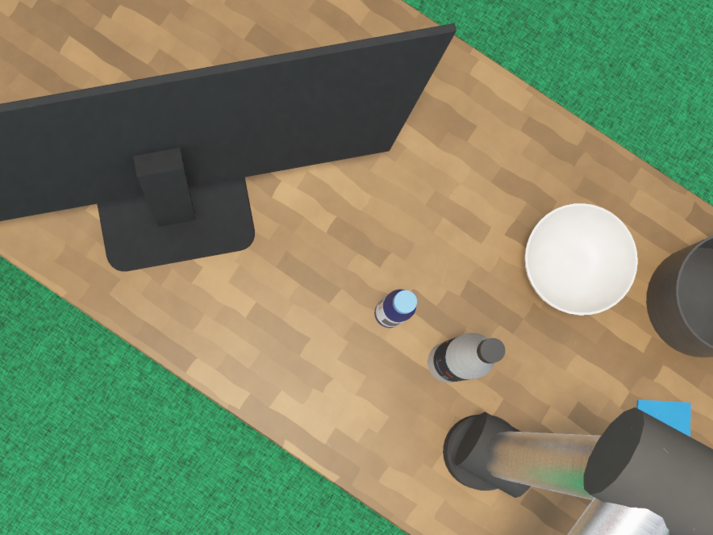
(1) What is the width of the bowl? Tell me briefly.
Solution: The bowl has a width of 15.5 cm.
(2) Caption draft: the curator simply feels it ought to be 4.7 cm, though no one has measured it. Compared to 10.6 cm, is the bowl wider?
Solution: Yep
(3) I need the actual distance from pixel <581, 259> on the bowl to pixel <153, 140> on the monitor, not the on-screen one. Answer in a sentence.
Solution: Between pixel <581, 259> on the bowl and pixel <153, 140> on the monitor, the distance is 67.9 cm.
